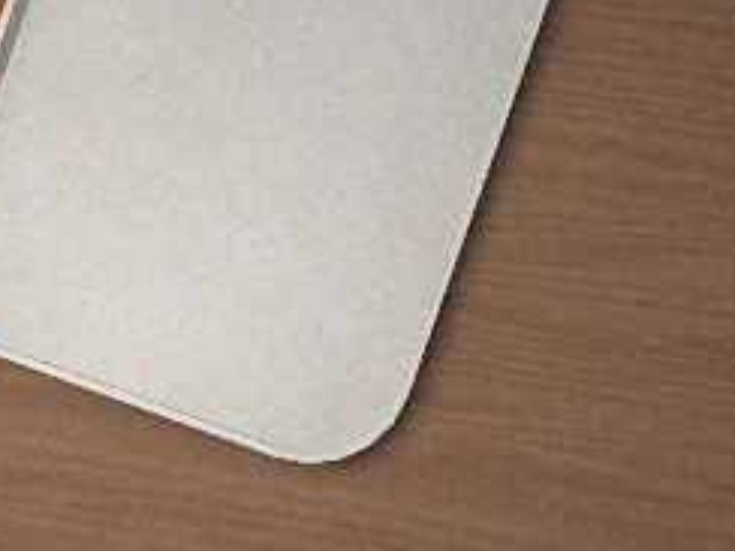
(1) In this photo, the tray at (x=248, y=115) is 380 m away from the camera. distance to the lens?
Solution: That 380 m doesn't fit this picture. I'd estimate 376 mm.
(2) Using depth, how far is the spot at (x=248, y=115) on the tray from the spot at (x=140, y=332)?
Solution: 87 mm
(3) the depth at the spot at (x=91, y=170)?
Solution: 374 mm
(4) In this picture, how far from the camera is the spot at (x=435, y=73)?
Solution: 379 mm
